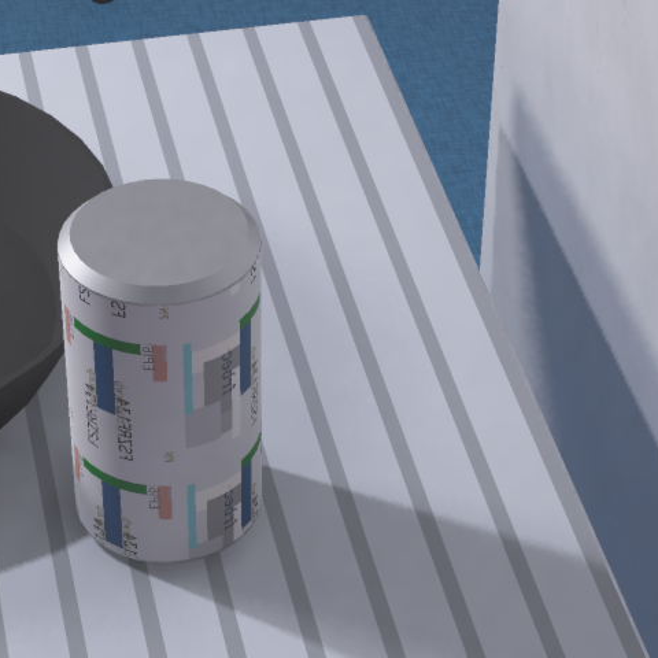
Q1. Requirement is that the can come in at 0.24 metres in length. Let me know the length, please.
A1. Around 0.133 metres.

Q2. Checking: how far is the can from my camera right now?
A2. Around 0.761 metres.

